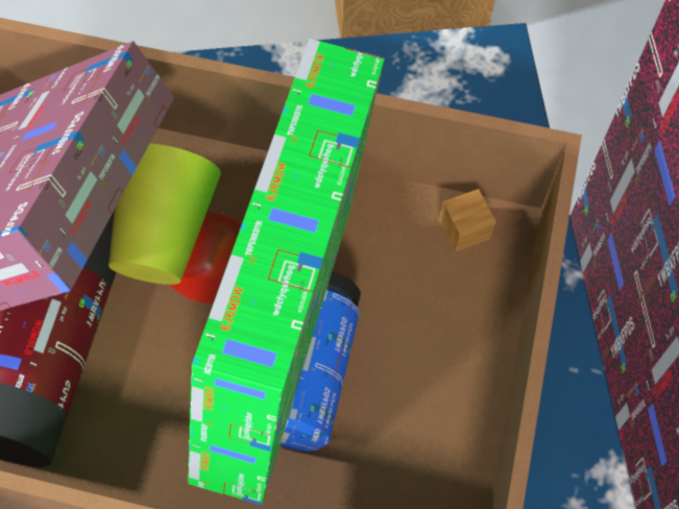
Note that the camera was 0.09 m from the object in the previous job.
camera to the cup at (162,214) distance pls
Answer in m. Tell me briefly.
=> Close to 0.95 m.
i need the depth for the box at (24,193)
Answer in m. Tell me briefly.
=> Estimated at 0.84 m.
